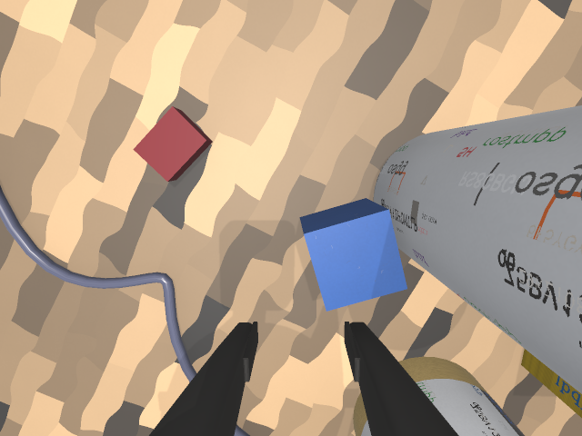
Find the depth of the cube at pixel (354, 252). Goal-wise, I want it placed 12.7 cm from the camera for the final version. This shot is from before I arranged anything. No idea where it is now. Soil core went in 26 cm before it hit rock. About 10.4 cm.
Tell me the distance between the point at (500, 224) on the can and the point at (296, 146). Around 8.7 cm, point to point.
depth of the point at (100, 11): 11.5 cm from the camera.
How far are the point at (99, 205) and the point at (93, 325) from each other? Around 5.7 cm.
